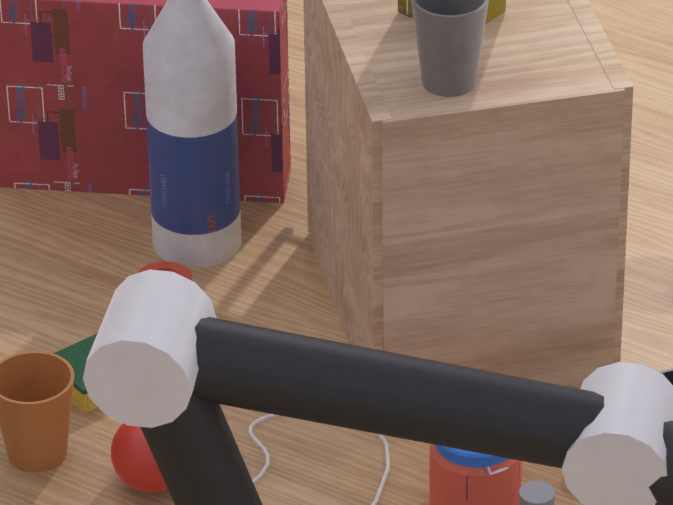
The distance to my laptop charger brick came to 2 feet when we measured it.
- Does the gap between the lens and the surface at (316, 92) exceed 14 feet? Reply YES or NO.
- NO.
